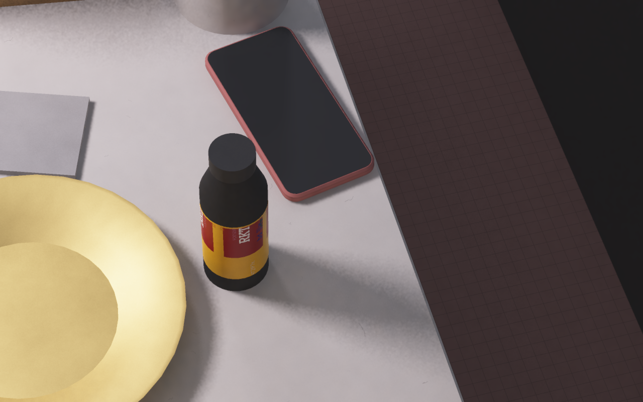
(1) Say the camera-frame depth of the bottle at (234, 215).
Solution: About 123 centimeters from the camera.
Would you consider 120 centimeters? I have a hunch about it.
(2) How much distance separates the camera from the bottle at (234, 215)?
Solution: Its depth is about 123 centimeters.
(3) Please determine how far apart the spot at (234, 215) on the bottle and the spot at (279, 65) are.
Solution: Just about 21 centimeters.
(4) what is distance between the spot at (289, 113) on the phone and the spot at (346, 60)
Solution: roughly 84 centimeters
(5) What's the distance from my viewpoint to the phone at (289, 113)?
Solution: Roughly 138 centimeters from the viewpoint.
